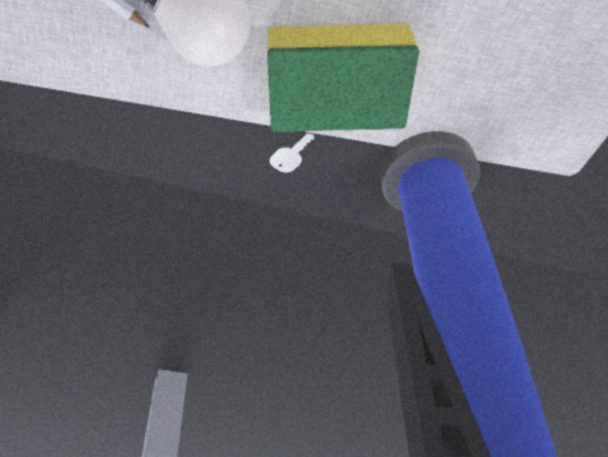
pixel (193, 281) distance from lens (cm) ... 203
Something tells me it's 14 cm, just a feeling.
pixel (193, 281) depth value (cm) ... 203
